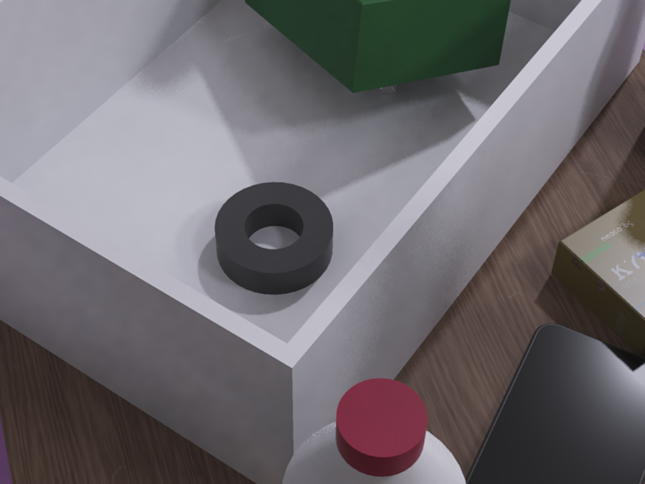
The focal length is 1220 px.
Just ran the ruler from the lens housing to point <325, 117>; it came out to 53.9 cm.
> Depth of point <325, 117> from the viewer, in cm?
53.9 cm.
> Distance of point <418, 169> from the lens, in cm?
52 cm.
